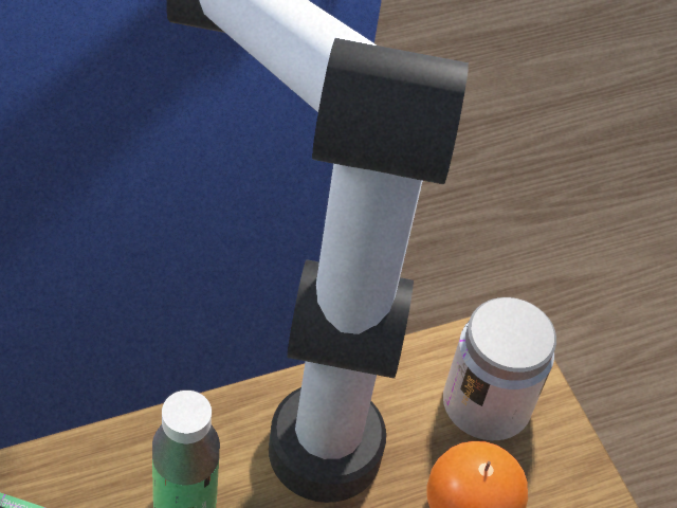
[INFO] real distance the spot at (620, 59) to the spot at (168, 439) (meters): 1.481
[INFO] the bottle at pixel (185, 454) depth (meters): 0.812
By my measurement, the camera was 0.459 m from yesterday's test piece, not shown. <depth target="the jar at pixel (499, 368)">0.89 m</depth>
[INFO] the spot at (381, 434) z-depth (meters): 0.919
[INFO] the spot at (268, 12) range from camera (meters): 0.777
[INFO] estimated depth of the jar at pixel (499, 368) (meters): 0.89
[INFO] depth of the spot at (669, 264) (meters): 1.863
